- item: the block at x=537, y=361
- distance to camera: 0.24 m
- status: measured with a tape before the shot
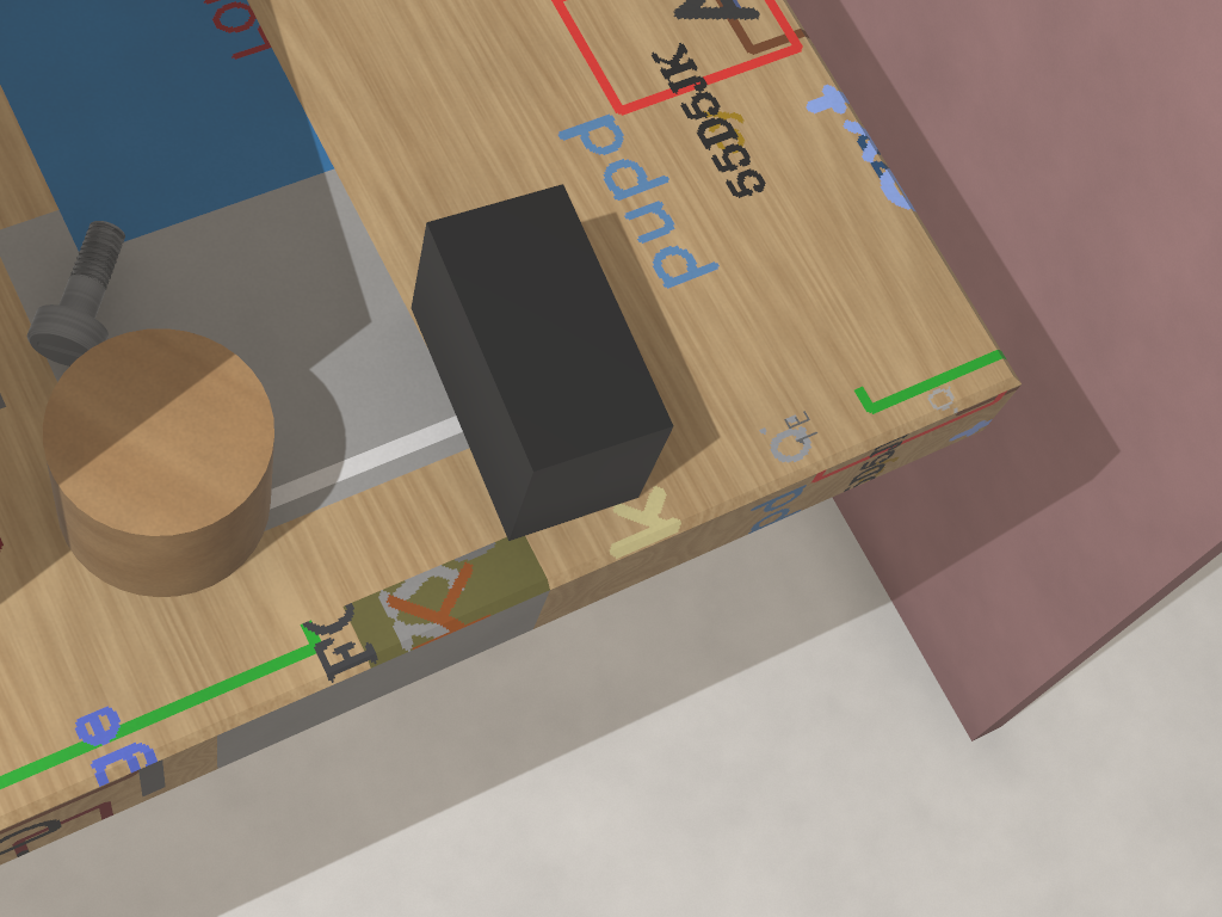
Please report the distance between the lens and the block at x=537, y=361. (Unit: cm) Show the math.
Distance from the camera = 24.0 cm, as given
So the depth is 24.0 cm.
